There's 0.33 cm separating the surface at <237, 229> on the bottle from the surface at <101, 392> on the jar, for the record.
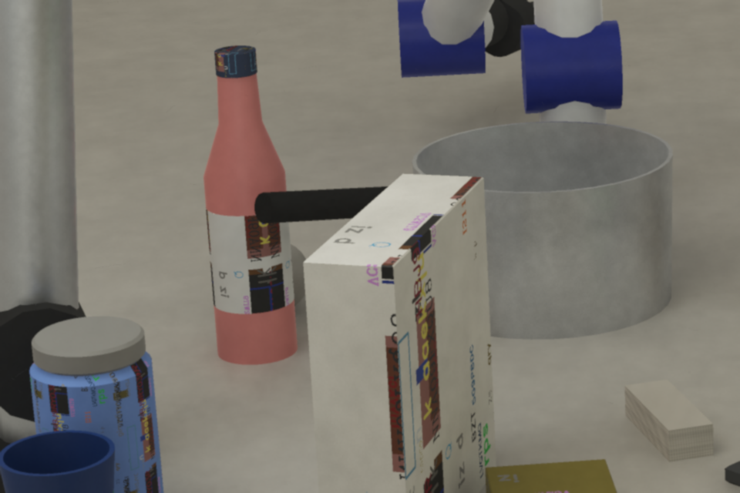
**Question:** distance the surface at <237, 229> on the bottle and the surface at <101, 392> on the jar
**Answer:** That 0.33 cm doesn't fit this picture. I'd estimate 0.33 m.

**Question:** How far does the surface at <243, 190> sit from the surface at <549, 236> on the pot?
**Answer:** Roughly 0.23 m.

